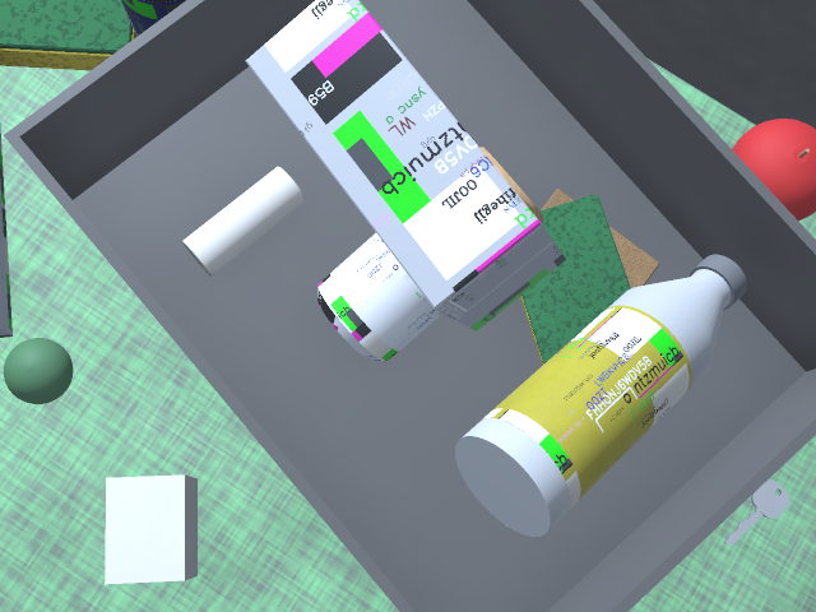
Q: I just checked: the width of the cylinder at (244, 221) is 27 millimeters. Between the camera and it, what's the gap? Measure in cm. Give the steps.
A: Real size ≈ 2.7 cm (your figure)
Edges: (231, 203), (258, 237)
Size in the image = sqrt((258 - 231)^2 + (237 - 203)^2) = 43 px
Focal length ≈ 1090 px
Distance from the camera = focal length * real size / size in the image = 1090 * 2.7 / 43 = 68.4 cm
